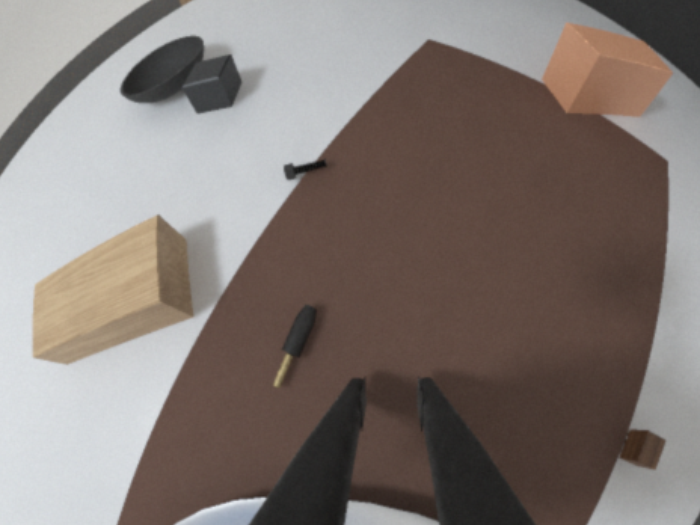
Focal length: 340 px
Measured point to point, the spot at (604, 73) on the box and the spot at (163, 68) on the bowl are 39 cm apart.
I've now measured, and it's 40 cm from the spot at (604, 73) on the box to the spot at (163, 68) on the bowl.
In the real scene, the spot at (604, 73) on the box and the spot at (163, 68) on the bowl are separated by 40 cm, point to point.
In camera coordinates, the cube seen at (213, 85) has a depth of 22 cm.
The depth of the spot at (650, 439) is 11 cm.
